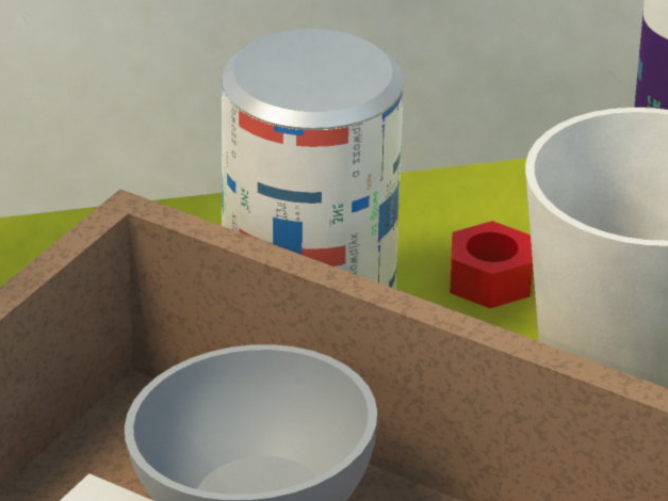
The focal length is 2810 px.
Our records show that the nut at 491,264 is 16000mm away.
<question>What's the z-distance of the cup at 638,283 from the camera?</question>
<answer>It's about 967mm away.</answer>
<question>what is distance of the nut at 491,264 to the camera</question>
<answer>It looks closer to 1102mm, so I'd double-check that 16000mm.</answer>
